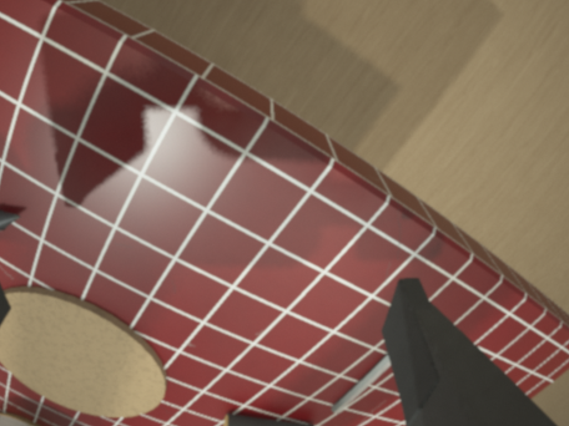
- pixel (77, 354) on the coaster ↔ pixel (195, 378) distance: 2.3 inches
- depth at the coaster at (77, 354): 6.4 inches
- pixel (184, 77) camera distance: 4.1 inches
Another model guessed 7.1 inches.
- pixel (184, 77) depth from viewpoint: 4.1 inches
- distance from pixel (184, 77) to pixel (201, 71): 0.4 inches
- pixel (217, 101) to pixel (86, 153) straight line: 1.8 inches
